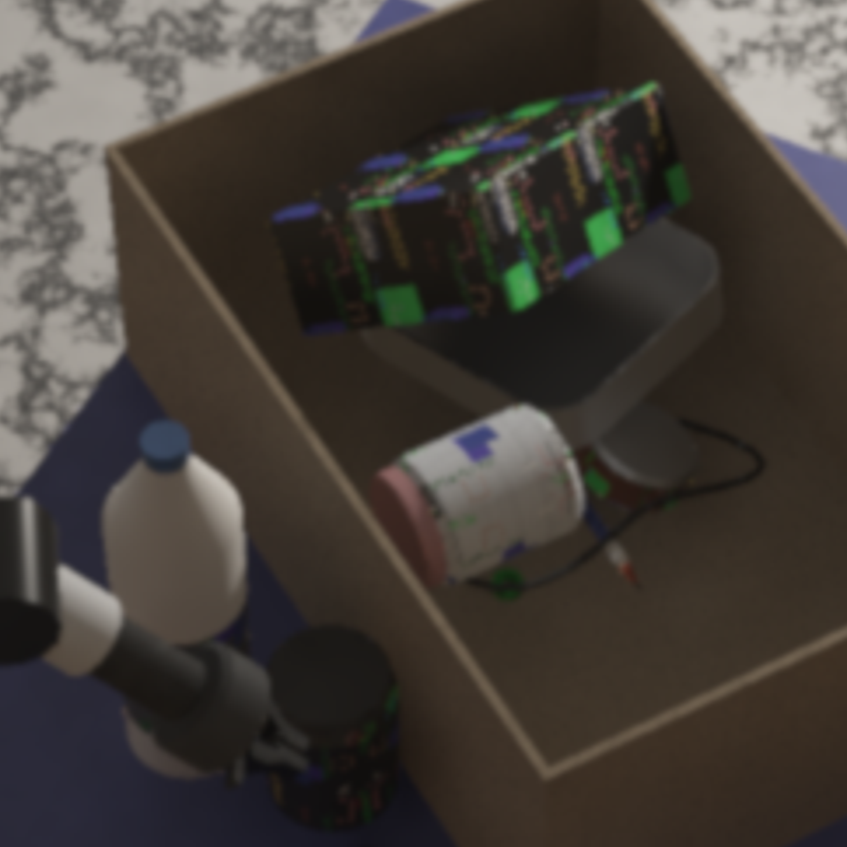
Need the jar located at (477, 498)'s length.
About 0.13 metres.
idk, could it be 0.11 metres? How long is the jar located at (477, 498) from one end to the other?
About 0.13 metres.
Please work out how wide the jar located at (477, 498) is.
About 0.08 metres.
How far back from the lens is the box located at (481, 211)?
About 2.59 metres.
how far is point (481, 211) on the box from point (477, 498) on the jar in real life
About 0.2 metres.
